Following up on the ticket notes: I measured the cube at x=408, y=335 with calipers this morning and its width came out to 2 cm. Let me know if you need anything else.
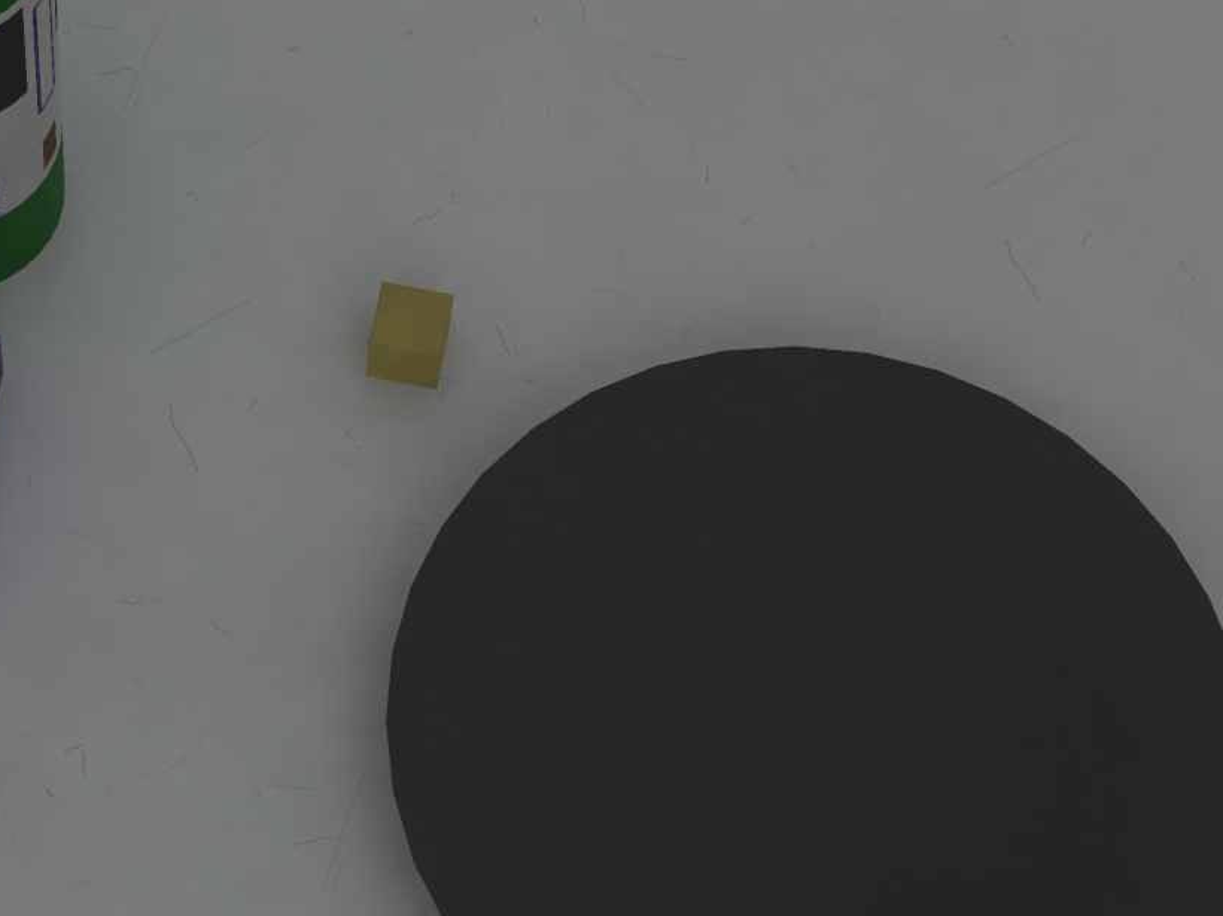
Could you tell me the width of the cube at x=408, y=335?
2 cm.
